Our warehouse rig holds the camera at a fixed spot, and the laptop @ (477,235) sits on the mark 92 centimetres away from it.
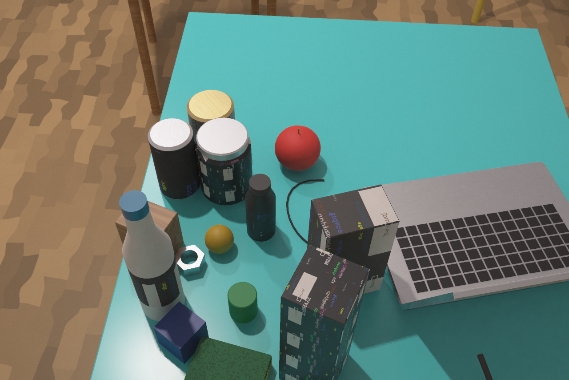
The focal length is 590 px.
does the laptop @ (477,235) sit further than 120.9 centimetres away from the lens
no
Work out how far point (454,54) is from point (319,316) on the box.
about 80.6 centimetres
